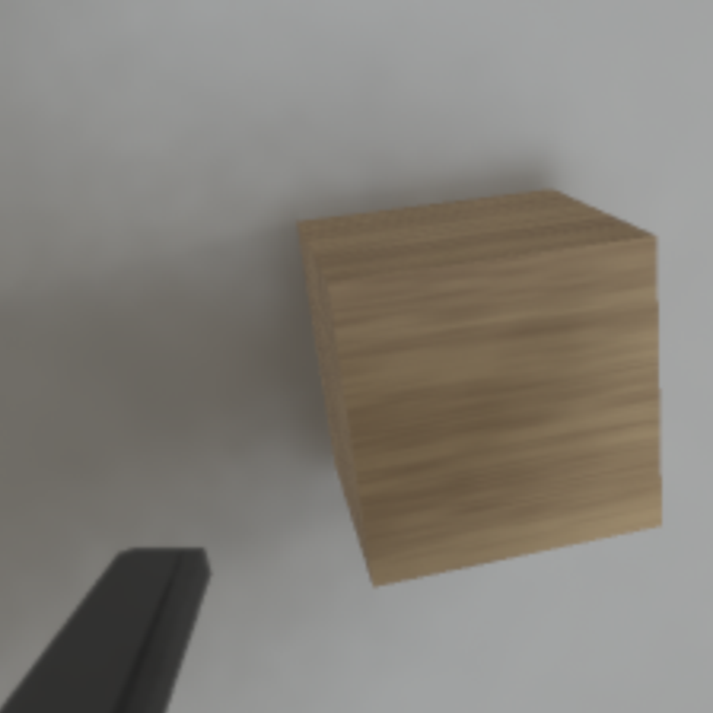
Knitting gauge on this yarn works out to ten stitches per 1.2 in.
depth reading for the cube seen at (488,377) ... 7 in
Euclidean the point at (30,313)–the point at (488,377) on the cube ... 4 in
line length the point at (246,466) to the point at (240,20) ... 3.8 in
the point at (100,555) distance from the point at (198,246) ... 3 in
